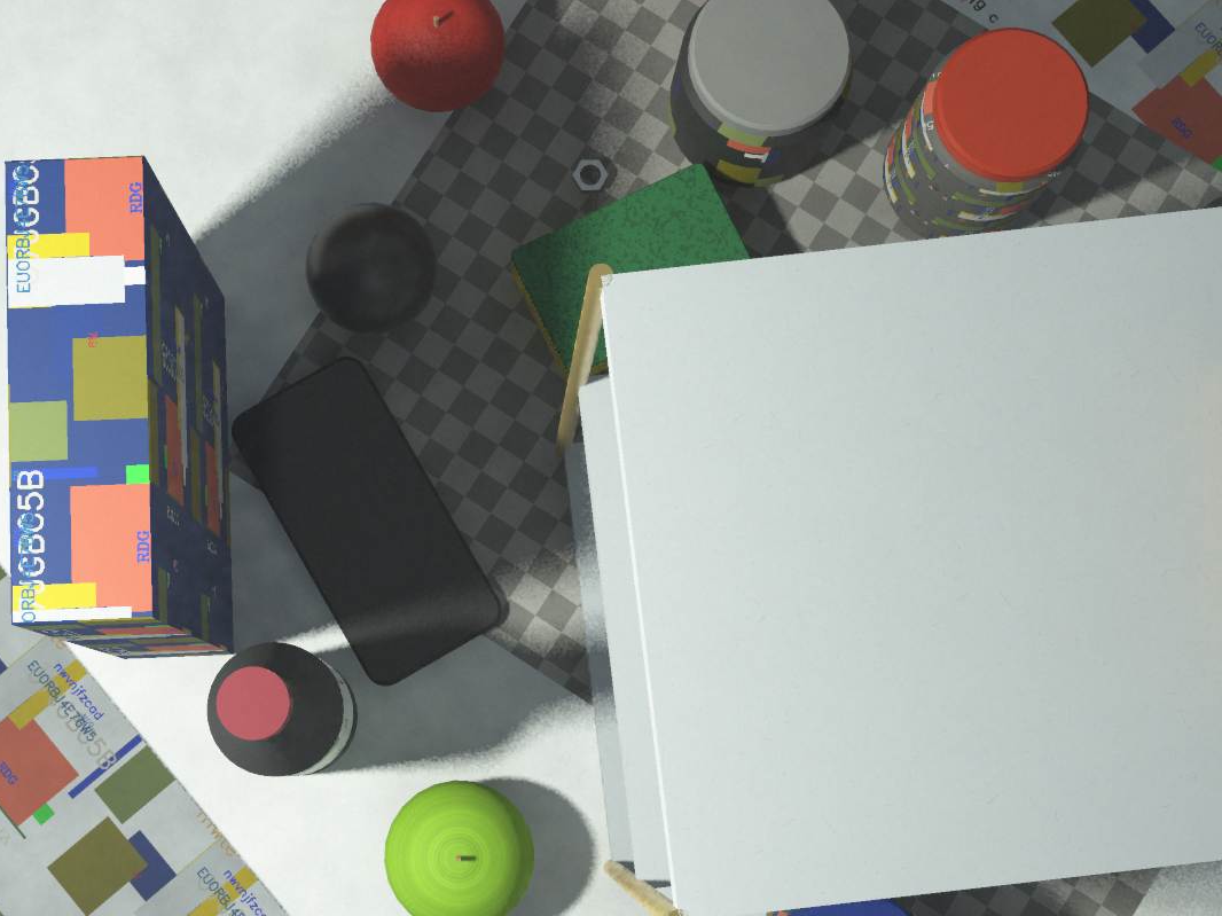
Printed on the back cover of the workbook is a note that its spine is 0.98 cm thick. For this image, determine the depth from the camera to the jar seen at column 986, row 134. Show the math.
Real span ≈ 7.4 cm
Opposite edges: (925, 84), (1045, 189)
Span in the image = √((1045 − 925)² + (189 − 84)²) = 159 px
Focal length ≈ 2370 px
Depth = focal length × real span ÷ span in the image = 2370 × 7.4 ÷ 159 = 110.3 cm
